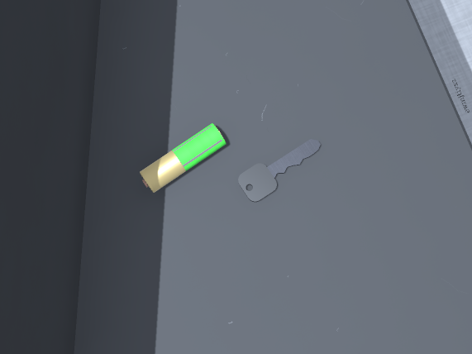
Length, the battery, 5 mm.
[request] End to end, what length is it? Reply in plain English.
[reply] That 5 mm doesn't fit this picture. I'd estimate 5 centimeters.
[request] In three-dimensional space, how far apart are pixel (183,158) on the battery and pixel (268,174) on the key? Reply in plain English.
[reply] It's about 4.9 centimeters.
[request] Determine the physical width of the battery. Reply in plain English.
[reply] roughly 1.3 centimeters
